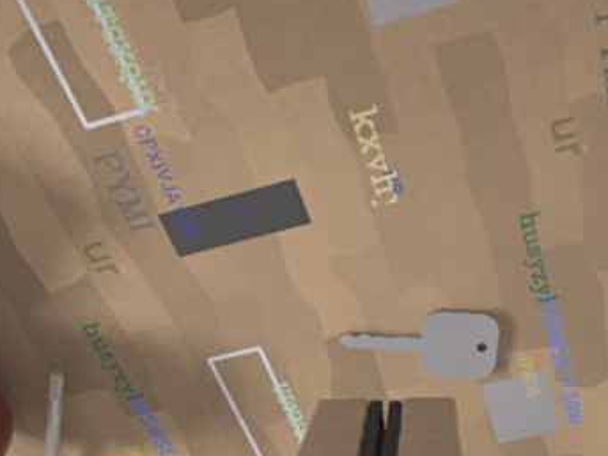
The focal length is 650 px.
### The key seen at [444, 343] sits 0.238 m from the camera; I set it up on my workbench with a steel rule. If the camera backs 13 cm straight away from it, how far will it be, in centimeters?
36.8 cm

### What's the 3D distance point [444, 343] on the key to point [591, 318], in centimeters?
5.7 cm

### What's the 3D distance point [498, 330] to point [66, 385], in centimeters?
17.2 cm

